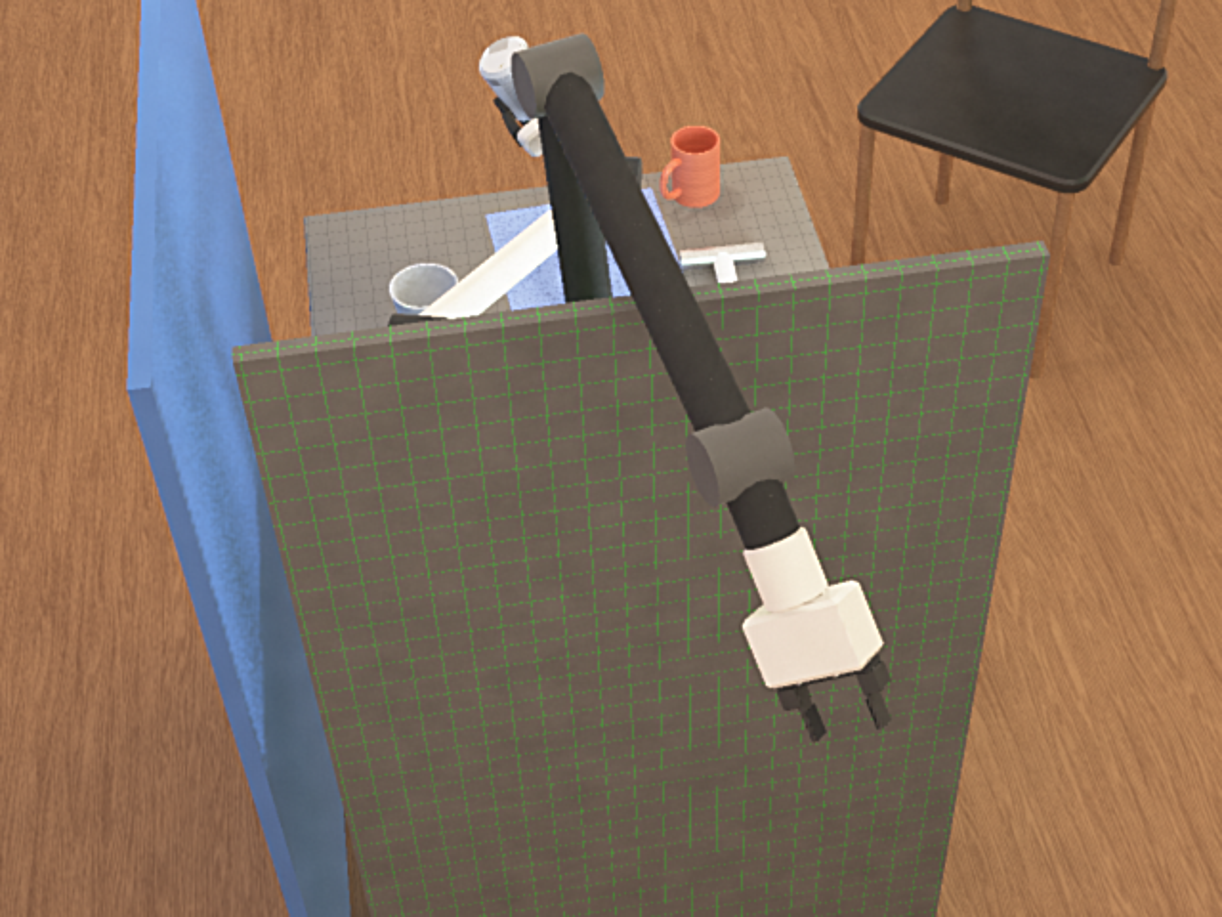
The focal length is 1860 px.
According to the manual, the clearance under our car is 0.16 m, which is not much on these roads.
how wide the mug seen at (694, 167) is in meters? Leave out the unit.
0.07
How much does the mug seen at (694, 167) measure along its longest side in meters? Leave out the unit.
0.11
